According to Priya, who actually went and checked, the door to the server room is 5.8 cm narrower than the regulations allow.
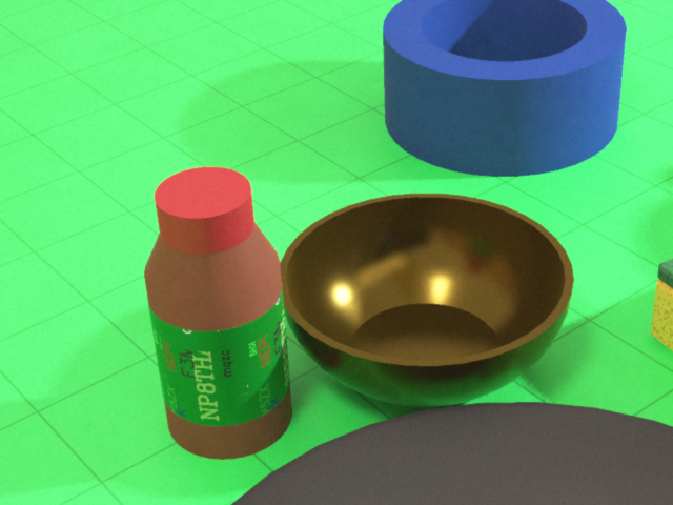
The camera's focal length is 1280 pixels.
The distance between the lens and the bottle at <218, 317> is 39.4 cm.
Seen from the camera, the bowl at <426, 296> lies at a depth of 48.8 cm.
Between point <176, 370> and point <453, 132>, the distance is 20.4 cm.
